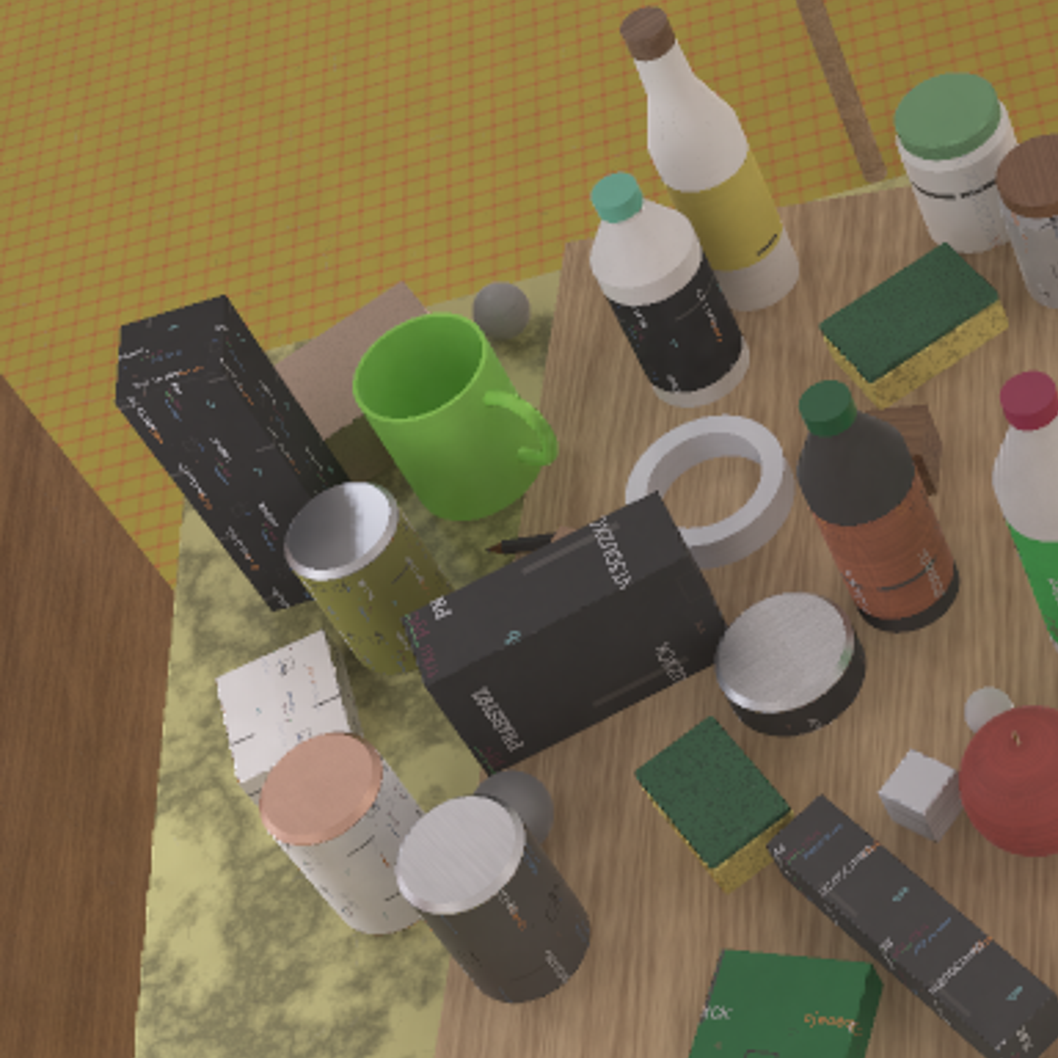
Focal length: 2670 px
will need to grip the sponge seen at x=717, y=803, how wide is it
6 cm
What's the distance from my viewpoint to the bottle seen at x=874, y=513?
150 cm
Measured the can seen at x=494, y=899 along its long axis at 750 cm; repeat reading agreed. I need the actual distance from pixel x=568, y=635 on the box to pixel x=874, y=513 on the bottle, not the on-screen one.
19 cm
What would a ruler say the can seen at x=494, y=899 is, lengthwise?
That 750 cm doesn't fit this picture. I'd estimate 12 cm.
